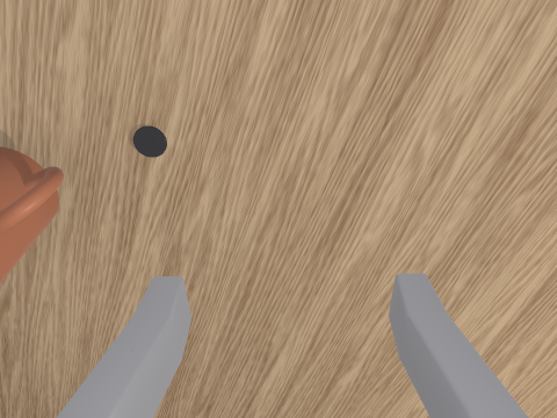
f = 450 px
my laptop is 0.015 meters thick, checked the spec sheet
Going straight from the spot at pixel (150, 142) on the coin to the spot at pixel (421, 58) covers 0.18 meters.
